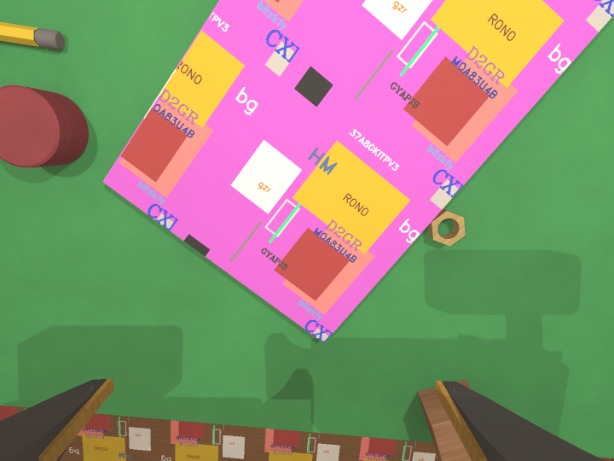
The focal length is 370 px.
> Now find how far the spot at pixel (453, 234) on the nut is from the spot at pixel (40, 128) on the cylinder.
24.3cm
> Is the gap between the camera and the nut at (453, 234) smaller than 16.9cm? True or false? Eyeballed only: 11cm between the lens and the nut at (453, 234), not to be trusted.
false
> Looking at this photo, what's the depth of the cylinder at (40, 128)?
Roughly 20.2cm.
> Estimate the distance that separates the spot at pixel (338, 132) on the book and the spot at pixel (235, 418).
I'd say 21.4cm.
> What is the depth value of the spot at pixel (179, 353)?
It's about 26.2cm away.
